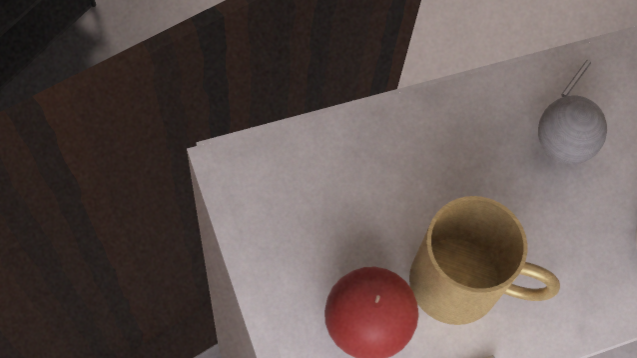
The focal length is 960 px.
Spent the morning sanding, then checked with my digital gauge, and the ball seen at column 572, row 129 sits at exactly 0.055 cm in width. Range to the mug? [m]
Estimated at 0.783 meters.

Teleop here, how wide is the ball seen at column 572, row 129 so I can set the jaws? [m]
About 0.055 meters, going by the photo. Is 0.055 cm a typo?

